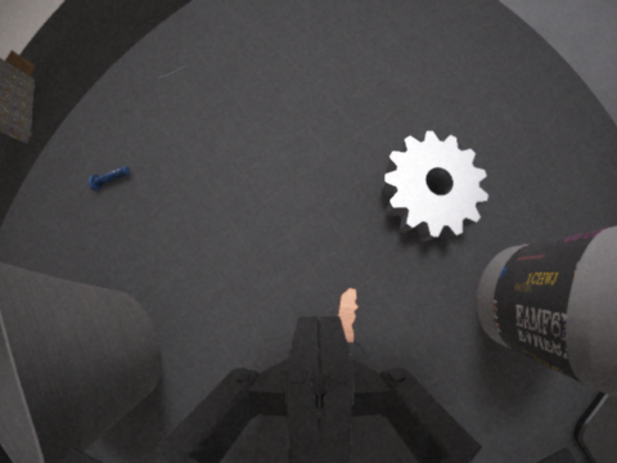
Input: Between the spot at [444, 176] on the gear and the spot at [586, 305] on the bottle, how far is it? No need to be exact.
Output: ~7 cm
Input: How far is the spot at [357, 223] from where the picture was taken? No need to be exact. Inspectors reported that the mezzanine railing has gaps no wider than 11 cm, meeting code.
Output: ~11 cm
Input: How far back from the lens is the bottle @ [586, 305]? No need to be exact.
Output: ~4 cm
